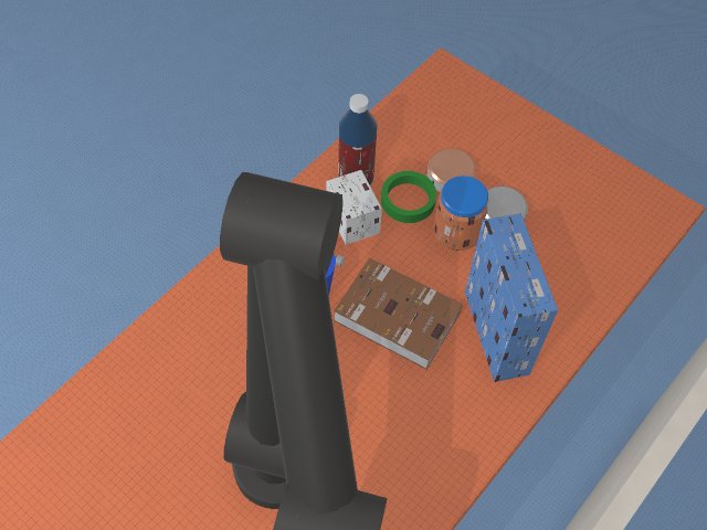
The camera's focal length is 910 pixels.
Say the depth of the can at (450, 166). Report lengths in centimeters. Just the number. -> 162.5
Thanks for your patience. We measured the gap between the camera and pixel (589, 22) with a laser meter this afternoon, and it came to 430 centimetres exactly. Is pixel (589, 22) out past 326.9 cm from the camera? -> yes
